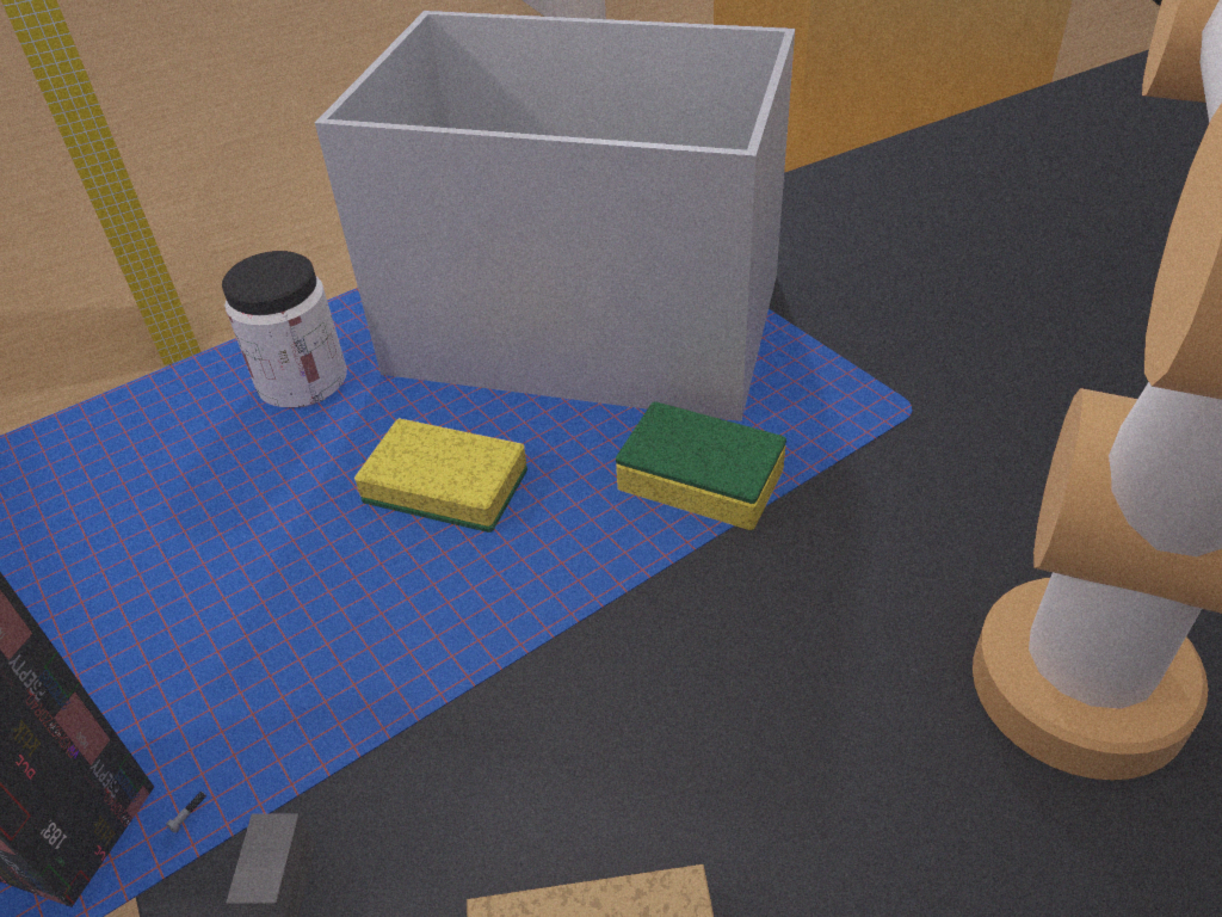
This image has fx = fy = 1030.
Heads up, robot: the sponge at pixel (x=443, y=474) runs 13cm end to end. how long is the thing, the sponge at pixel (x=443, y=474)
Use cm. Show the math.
Physical span: about 13.0 cm, as given
There's nothing to calculate: the length is 13.0 cm.
